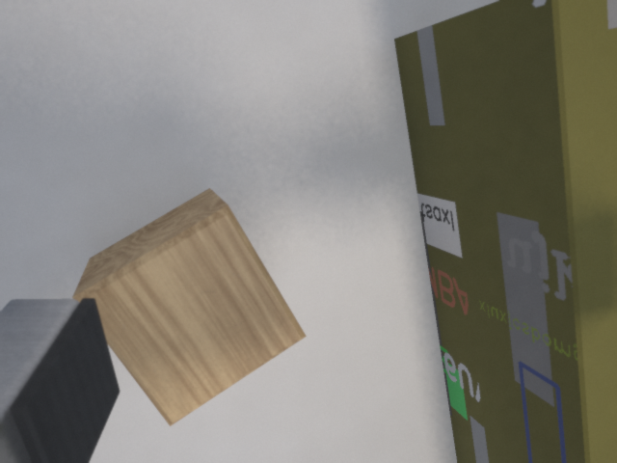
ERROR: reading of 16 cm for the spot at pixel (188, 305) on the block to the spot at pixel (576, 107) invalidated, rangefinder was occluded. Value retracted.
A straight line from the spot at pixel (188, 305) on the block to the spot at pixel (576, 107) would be 9.2 cm long.
